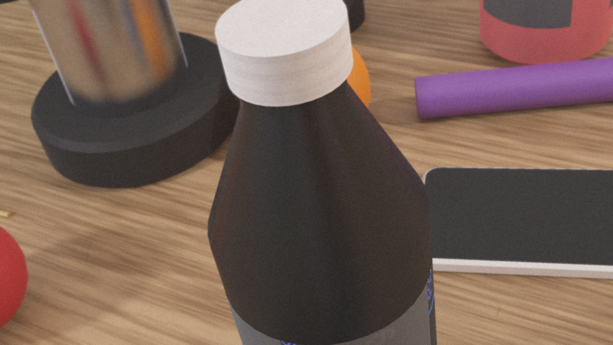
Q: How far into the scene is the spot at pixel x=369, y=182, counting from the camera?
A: 0.182 metres
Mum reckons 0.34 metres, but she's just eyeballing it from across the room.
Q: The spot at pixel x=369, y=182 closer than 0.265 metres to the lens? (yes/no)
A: Yes
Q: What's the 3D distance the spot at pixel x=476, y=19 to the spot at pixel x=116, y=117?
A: 0.258 metres
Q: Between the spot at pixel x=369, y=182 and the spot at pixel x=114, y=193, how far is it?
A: 0.291 metres
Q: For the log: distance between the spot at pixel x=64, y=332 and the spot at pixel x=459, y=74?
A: 0.257 metres
